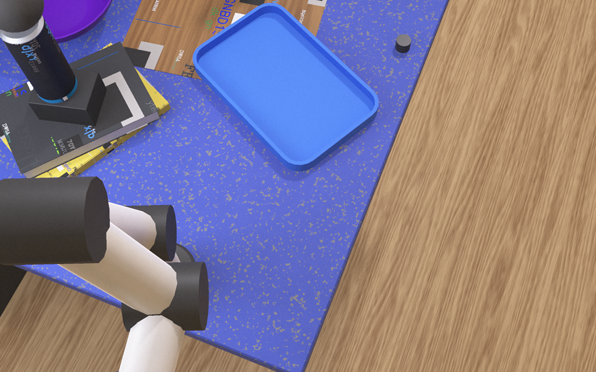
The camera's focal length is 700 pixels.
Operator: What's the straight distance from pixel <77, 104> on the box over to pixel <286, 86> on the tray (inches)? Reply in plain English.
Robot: The segment joining pixel <77, 104> on the box and pixel <286, 86> on the tray has a length of 11.4 in.
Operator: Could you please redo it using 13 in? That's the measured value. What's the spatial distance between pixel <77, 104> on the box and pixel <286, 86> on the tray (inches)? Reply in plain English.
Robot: A string stretched from pixel <77, 104> on the box to pixel <286, 86> on the tray would measure 13 in.
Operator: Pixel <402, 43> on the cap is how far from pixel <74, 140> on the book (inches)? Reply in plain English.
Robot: Measured point to point, pixel <74, 140> on the book and pixel <402, 43> on the cap are 21.7 in apart.
